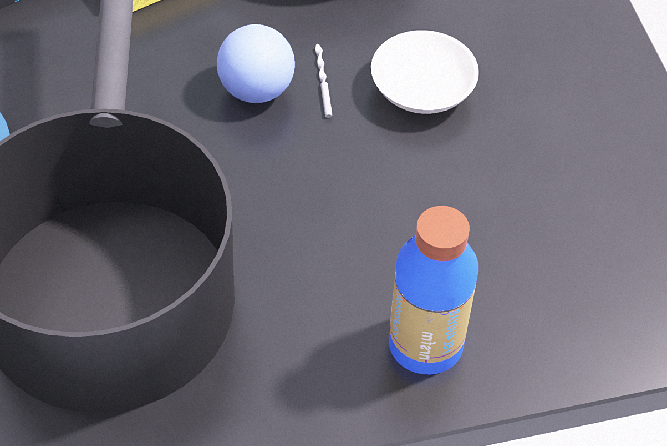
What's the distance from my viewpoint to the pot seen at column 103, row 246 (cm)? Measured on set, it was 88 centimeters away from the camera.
88 centimeters

